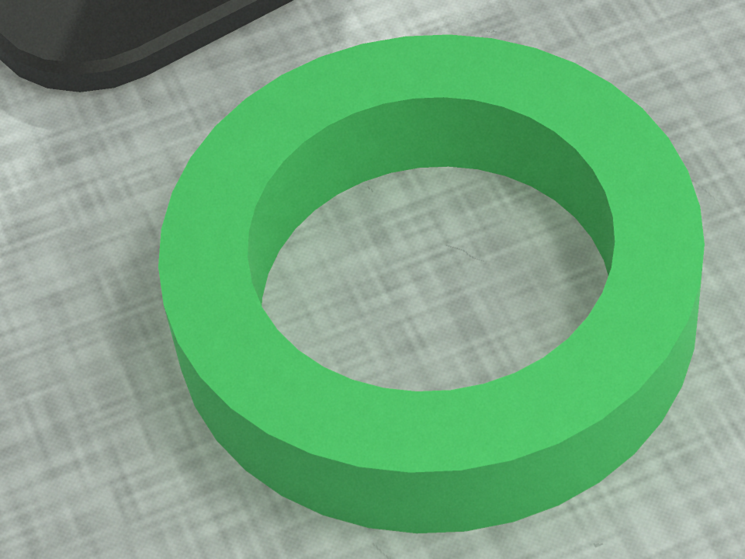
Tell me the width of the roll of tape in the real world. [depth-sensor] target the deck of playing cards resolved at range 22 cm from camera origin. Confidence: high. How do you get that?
Depth ≈ 42.4 cm
Endpoints: (159, 259), (697, 308)
Apparent size = √((697 − 159)² + (308 − 259)²) = 540 px
Focal length ≈ 2080 px
Physical size = depth × apparent size / focal length = 42.4 × 540 / 2080 = 11.0 cm
